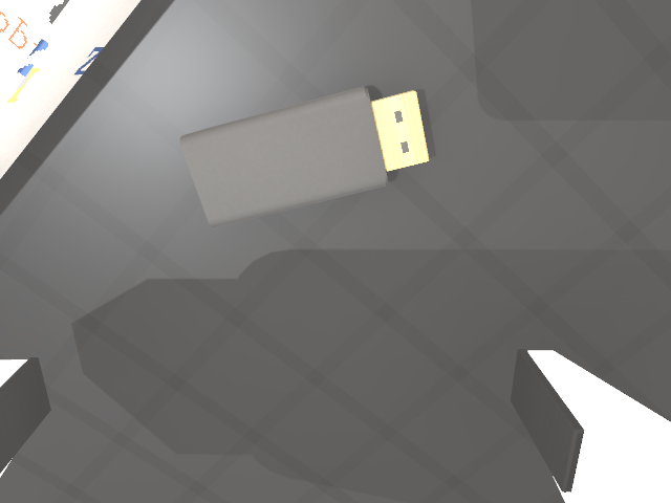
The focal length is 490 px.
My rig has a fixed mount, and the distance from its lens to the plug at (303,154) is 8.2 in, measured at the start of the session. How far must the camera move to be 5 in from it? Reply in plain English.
It works out to 3.2 in.
